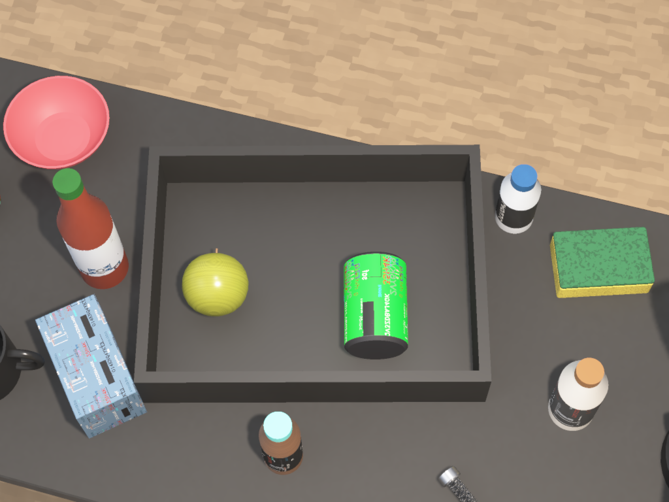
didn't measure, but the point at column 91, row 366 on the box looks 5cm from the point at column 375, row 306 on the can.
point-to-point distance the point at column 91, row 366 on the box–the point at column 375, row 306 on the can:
33cm
